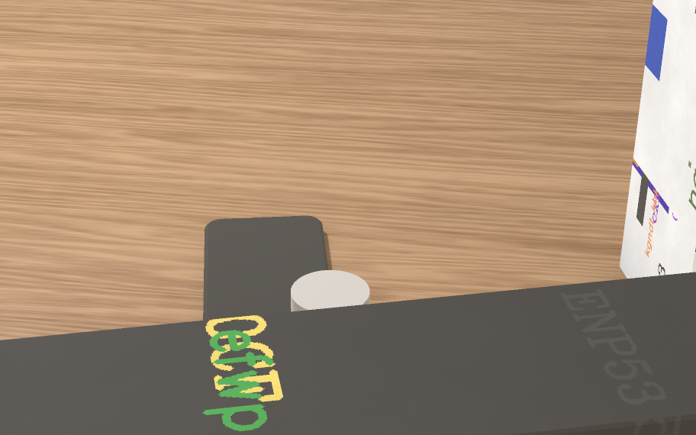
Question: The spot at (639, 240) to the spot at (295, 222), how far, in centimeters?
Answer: 19.5

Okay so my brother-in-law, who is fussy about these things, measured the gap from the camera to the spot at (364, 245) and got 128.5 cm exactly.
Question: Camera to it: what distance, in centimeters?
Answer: 128.5

